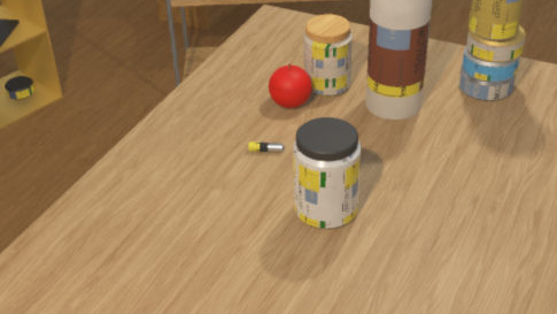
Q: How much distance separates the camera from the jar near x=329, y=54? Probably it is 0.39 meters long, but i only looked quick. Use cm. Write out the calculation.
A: Actual span ≈ 12.6 cm
Endpoints: (328, 15), (328, 96)
Apparent span = 96 - 15 = 81 px
Focal length ≈ 830 px
Distance from the camera = focal length * actual span / apparent span = 830 * 12.6 / 81 = 129.1 cm
